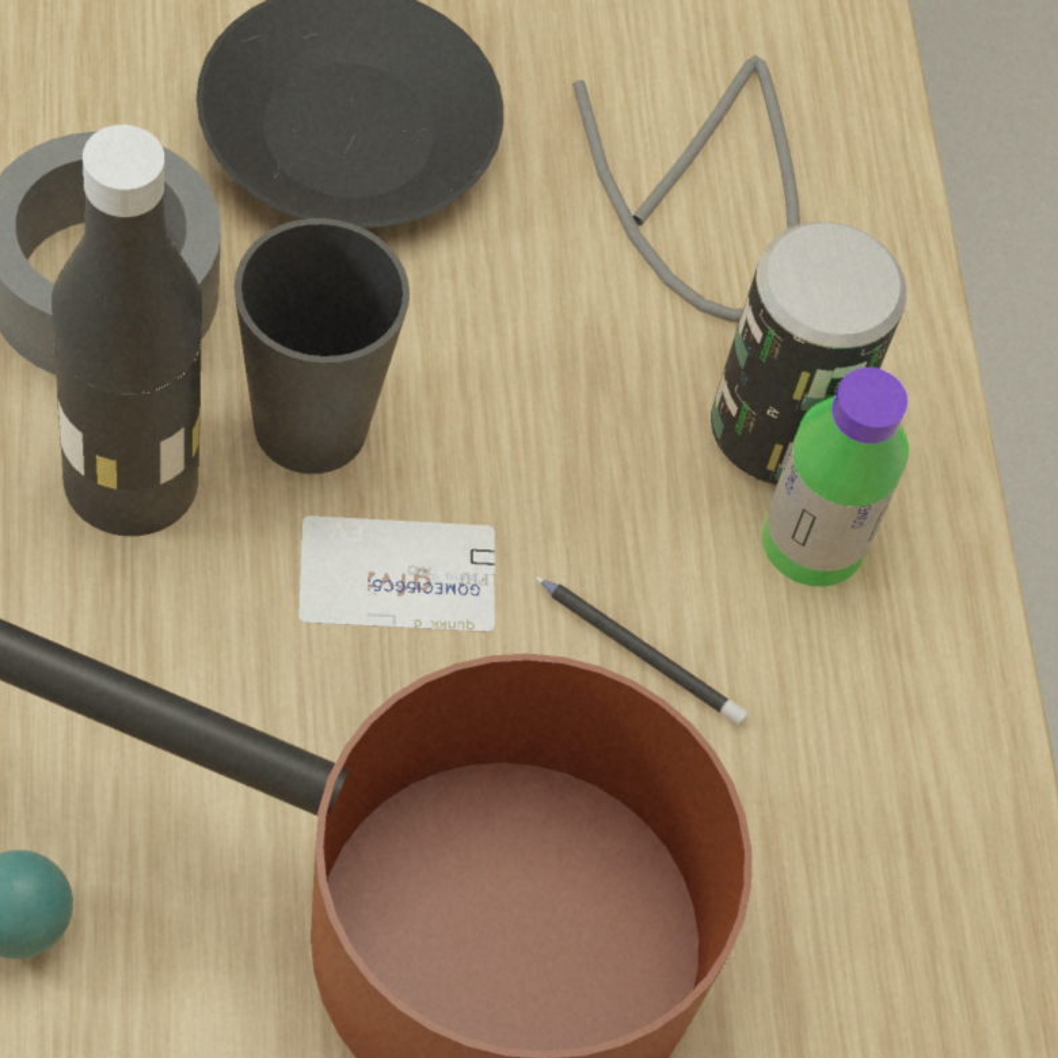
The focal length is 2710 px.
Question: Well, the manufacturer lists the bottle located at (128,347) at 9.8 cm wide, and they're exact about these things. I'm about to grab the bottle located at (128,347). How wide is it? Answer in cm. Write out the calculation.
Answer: Actual size = 9.8 cm (as stated)
So the width is 9.8 cm.
